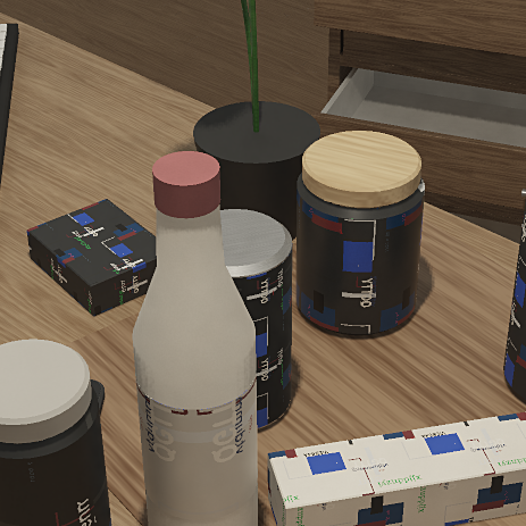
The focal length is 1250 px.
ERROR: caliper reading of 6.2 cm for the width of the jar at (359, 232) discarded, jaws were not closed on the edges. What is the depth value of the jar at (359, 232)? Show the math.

Real size ≈ 7.9 cm
Endpoints: (296, 232), (421, 233)
Apparent size = √((421 - 296)² + (233 - 232)²) = 125 px
Distance = focal length × real size / apparent size = 1250 × 7.9 / 125 = 79.0 cm
